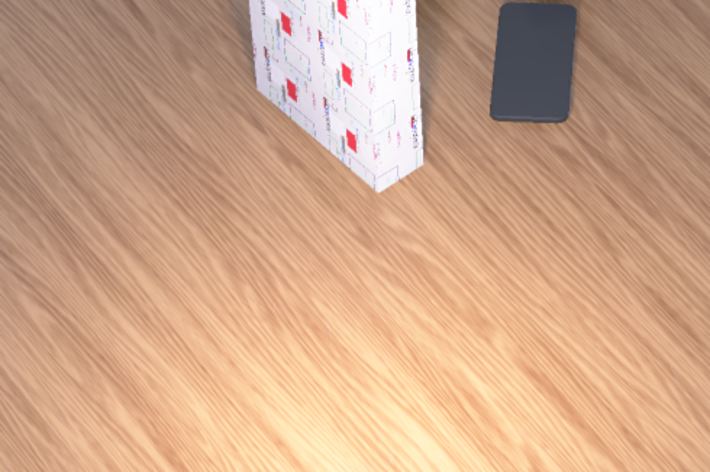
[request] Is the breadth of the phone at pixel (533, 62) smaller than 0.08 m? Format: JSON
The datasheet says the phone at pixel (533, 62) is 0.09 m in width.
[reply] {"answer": false}
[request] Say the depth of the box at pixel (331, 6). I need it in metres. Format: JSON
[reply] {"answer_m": 4.59}
